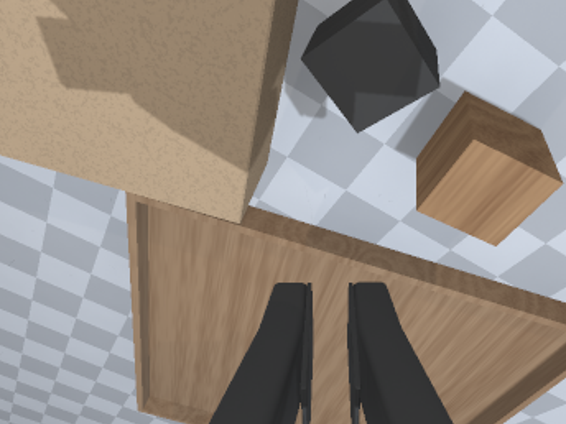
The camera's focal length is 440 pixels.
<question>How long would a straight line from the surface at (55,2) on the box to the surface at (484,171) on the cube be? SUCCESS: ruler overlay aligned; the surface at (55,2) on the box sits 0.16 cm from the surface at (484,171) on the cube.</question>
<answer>About 0.16 metres, going by the photo. Is 0.16 cm a typo?</answer>
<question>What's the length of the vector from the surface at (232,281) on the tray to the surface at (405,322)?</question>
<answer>0.122 metres</answer>
